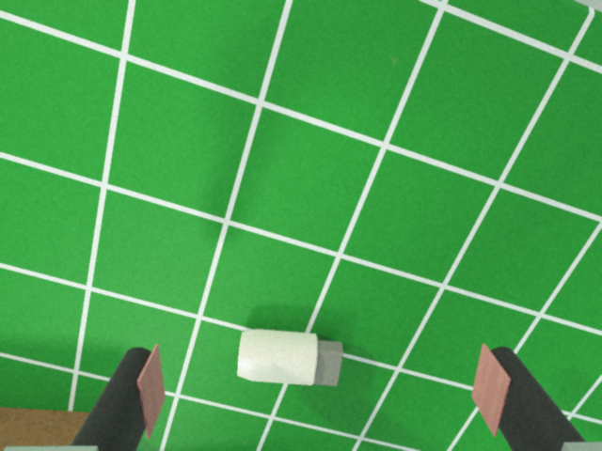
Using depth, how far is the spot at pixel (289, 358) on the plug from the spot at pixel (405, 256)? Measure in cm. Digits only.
6.1
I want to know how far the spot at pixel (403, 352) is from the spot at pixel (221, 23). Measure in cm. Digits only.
14.6
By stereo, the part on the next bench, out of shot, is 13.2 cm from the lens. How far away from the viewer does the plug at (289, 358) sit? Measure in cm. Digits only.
15.5
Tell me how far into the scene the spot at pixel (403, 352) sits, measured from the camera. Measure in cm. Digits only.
17.3
